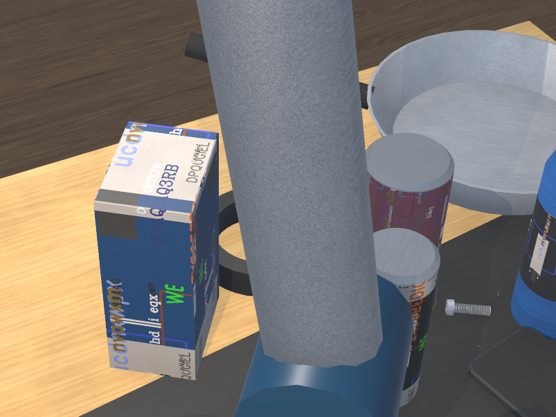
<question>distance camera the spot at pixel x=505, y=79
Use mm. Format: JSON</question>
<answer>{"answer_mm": 1105}</answer>
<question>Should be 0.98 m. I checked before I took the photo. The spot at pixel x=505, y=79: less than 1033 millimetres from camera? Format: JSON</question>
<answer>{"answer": true}</answer>
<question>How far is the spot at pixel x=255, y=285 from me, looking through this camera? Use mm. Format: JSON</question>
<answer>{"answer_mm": 552}</answer>
